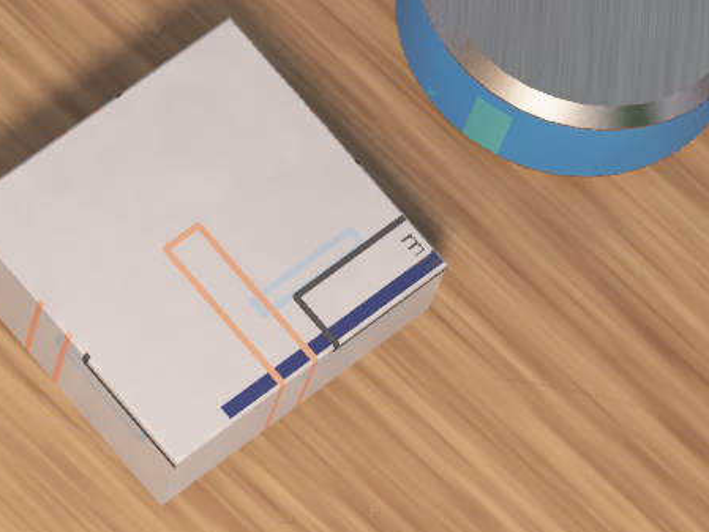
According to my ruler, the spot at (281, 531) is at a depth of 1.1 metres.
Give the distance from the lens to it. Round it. 1.1 metres
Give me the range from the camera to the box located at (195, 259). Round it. 1.1 metres
